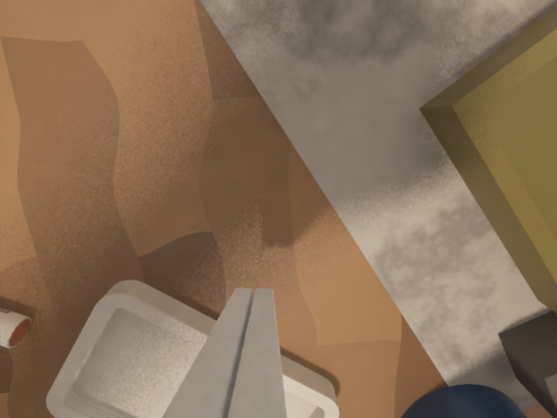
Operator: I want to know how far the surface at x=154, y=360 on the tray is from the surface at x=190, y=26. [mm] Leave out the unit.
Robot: 153
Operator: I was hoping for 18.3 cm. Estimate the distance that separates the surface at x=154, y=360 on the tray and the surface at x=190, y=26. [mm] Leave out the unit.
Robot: 153
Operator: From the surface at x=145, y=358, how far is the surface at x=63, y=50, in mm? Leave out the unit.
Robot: 141
